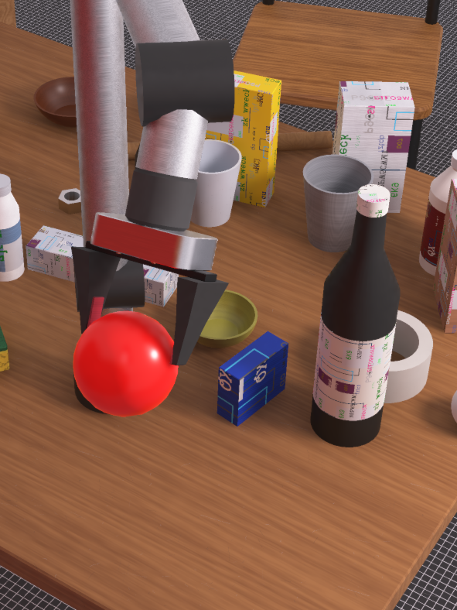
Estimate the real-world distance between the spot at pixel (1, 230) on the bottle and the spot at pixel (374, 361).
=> ~0.49 metres
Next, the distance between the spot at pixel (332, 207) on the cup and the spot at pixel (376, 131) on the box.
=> ~0.124 metres
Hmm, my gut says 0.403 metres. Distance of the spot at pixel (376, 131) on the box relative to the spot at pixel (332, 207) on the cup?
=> ~0.124 metres
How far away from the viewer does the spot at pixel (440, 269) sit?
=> ~1.516 metres
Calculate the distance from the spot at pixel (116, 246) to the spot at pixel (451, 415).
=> ~0.56 metres
